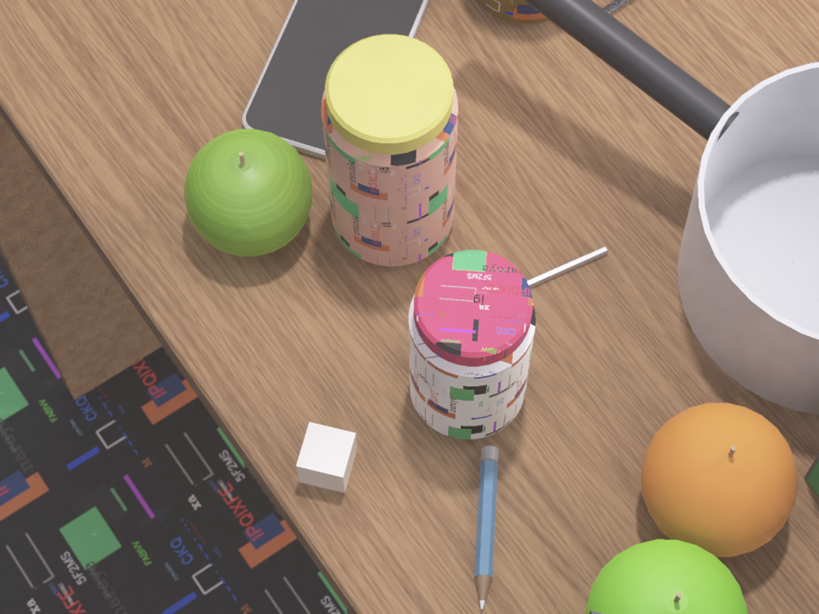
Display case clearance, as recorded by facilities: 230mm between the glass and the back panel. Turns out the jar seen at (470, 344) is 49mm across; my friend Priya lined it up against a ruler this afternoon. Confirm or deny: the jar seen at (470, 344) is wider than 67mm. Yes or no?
No.
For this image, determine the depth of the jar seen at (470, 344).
670mm.
